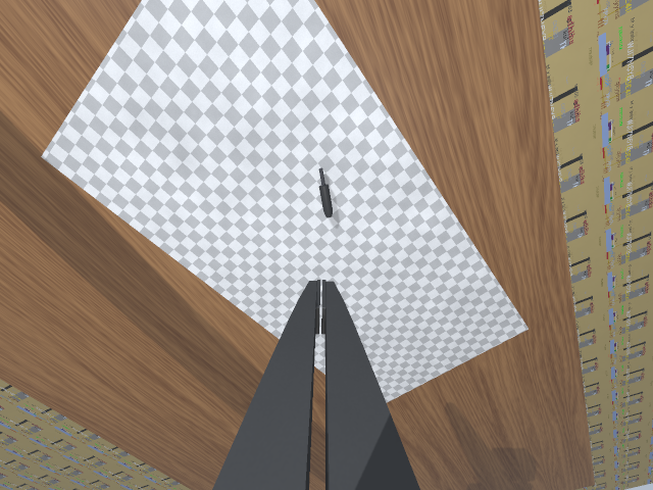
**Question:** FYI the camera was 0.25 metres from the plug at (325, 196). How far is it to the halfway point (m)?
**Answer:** 0.125 metres

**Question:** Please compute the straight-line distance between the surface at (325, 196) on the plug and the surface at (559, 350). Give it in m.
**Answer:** 0.443 metres

